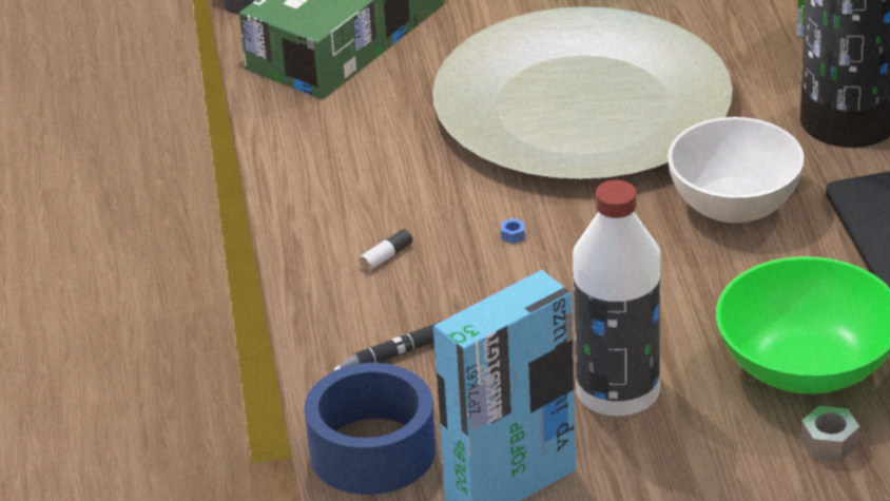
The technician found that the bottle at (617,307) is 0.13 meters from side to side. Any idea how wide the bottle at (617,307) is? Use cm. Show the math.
Physical span = 13.0 cm (given)
No estimate is needed, so the answer is 13.0 cm.
